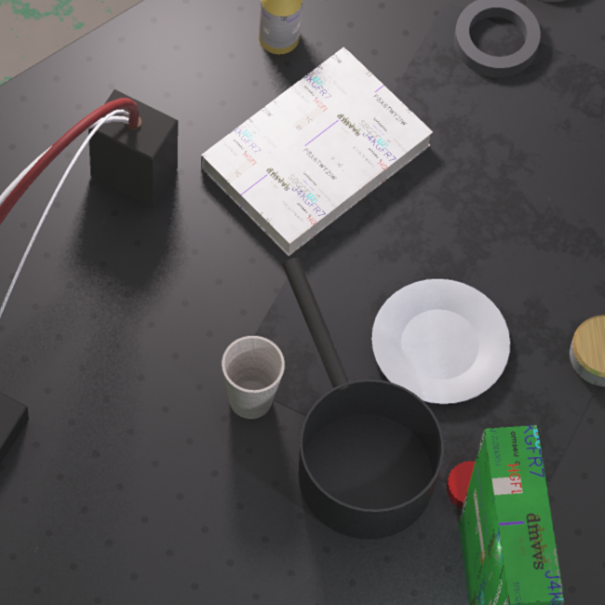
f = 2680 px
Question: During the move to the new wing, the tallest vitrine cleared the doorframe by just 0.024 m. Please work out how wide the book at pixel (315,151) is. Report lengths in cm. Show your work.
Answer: Distance from the camera ≈ 342.9 cm
Edges: (276, 98), (357, 201)
Size in the image = √((357 − 276)² + (201 − 98)²) = 131 px
True size = distance from the camera × size in the image ÷ focal length = 342.9 × 131 ÷ 2680 = 16.8 cm
